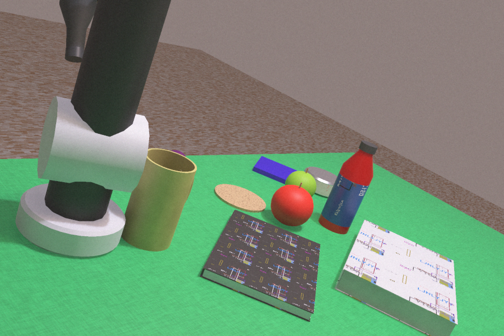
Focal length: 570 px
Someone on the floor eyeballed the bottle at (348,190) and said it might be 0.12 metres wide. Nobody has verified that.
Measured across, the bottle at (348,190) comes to 0.06 metres.
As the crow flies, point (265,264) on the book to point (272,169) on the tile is 0.43 metres.
